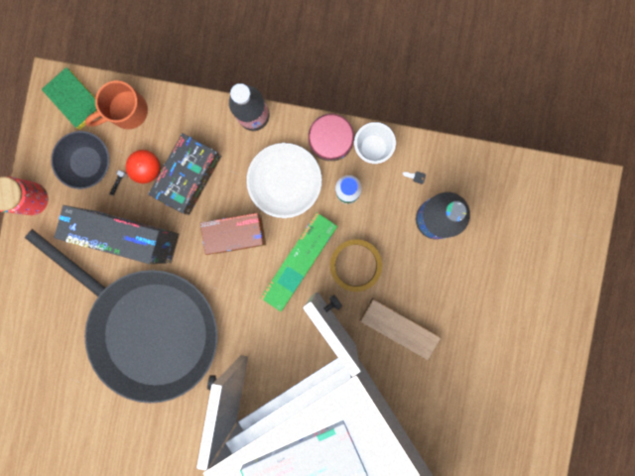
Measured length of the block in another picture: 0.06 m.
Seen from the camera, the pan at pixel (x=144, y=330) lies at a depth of 1.7 m.
